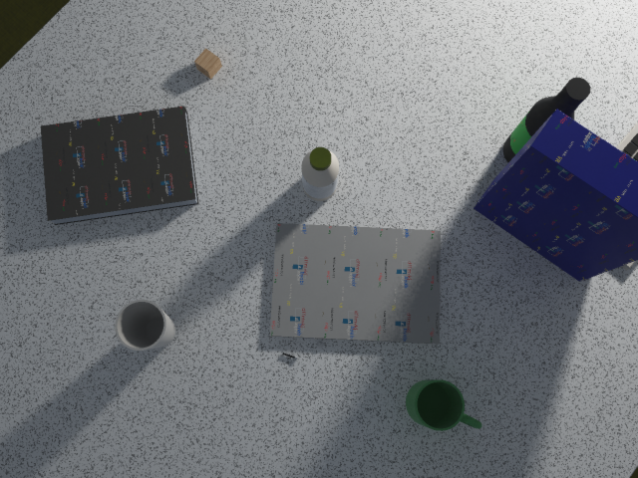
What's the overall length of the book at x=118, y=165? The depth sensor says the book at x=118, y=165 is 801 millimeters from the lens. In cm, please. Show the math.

Depth = 80.1 cm (given)
Endpoints: (44, 176), (192, 155)
Size in pixels = √((192 - 44)² + (176 - 155)²) = 149 px
Focal length ≈ 680 px
Actual size = depth · size in pixels / focal length = 80.1 · 149 / 680 = 17.6 cm
